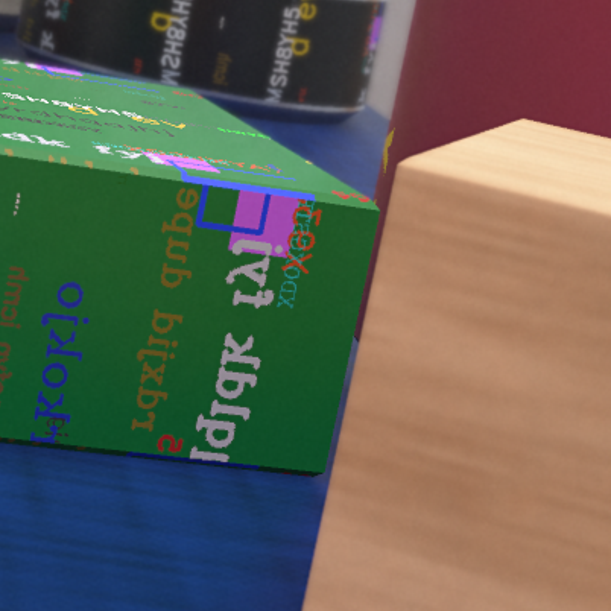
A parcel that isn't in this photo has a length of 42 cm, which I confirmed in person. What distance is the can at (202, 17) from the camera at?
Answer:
roughly 50.1 cm
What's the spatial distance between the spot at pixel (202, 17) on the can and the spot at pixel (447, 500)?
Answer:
roughly 36.1 cm
